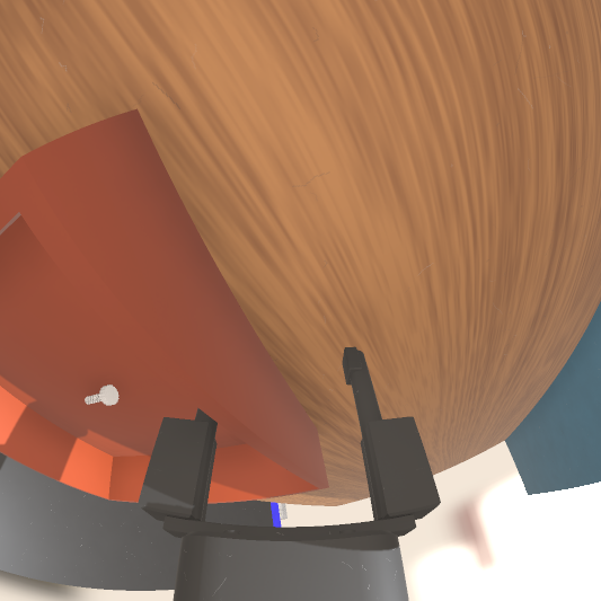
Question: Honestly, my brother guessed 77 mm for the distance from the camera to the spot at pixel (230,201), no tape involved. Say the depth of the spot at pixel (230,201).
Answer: ~103 mm.

